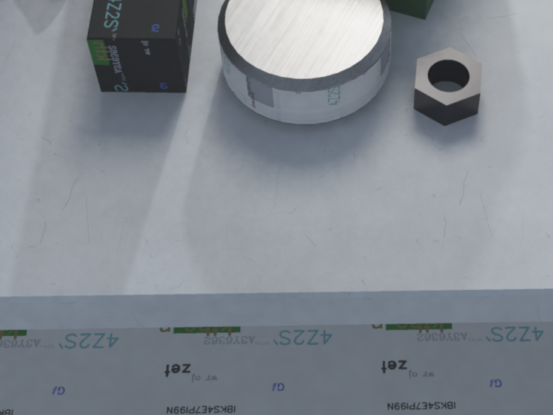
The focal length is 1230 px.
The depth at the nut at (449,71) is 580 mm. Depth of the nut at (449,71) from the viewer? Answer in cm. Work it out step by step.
Distance from the camera = 58.0 cm, as given
There's nothing to calculate: the depth is 58.0 cm.
